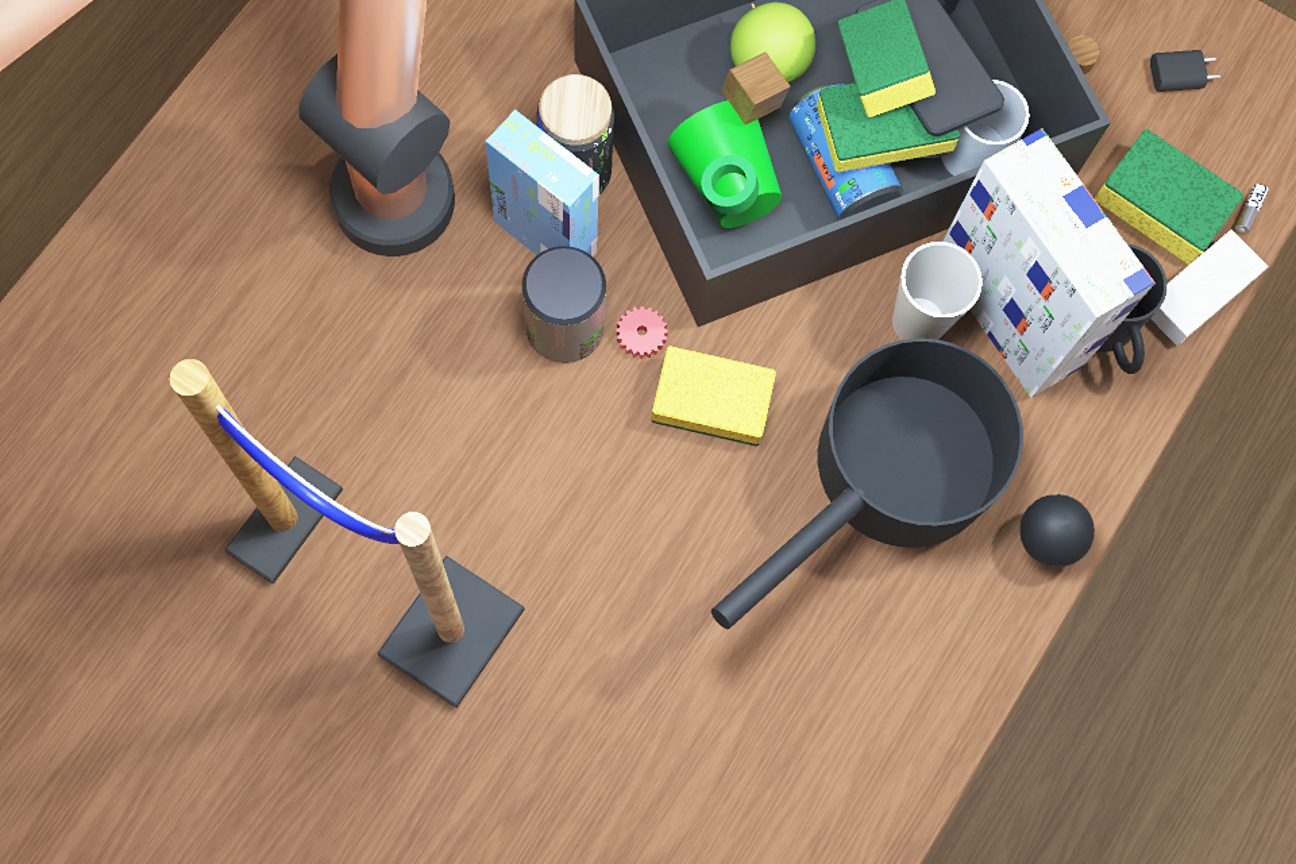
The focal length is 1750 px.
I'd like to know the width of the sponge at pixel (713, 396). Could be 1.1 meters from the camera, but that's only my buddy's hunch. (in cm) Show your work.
Distance from the camera ≈ 158.5 cm
Edges: (659, 384), (767, 408)
Apparent size = √((767 − 659)² + (408 − 384)²) = 111 px
Physical size = distance from the camera × apparent size / focal length = 158.5 × 111 / 1750 = 10.1 cm
